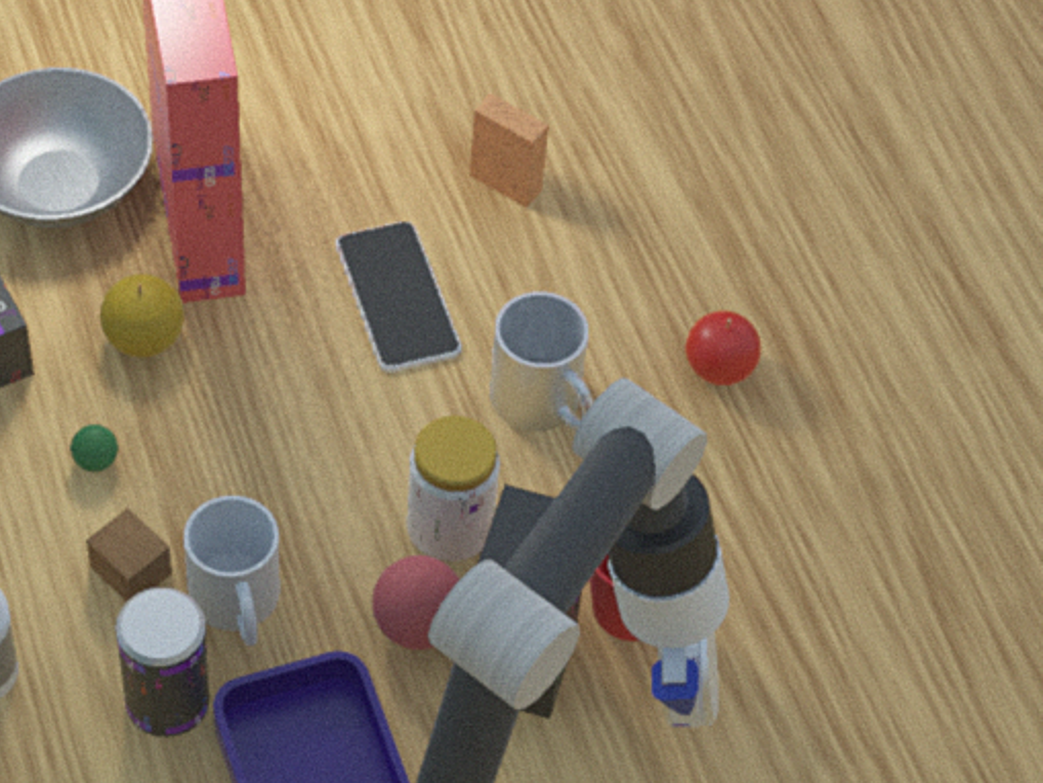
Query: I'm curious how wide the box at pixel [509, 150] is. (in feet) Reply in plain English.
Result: About 0.2ft.
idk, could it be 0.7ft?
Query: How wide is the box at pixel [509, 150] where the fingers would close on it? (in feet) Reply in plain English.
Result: Looks like 0.2ft.
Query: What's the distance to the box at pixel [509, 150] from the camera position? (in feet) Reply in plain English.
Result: 7.7ft.
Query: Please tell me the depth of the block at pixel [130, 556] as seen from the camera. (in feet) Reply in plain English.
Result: The camera is 6.9ft from the block at pixel [130, 556].
